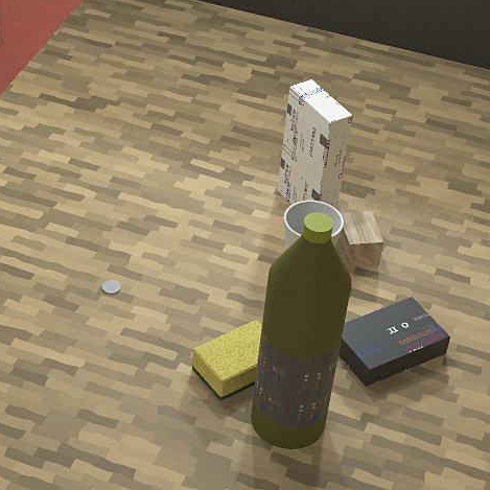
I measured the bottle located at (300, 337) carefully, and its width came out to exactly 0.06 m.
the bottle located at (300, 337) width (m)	0.06
